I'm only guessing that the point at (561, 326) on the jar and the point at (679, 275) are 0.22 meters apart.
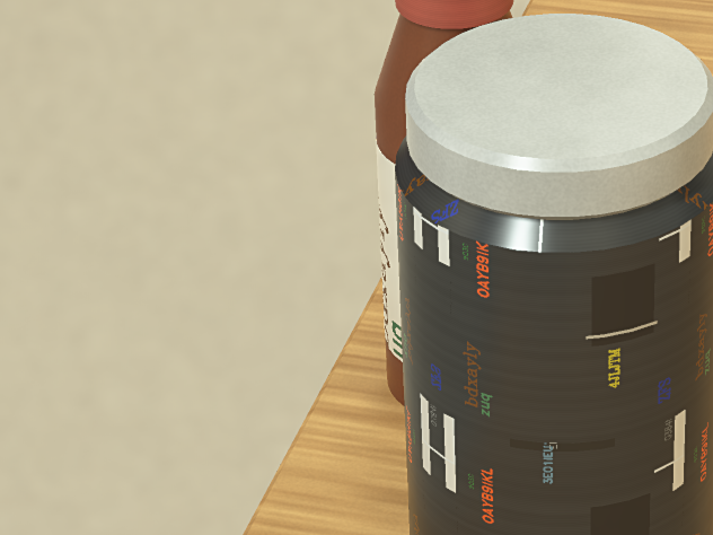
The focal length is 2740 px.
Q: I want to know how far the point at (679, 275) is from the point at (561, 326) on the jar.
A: 0.028 meters
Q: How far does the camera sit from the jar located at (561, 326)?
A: 0.587 meters
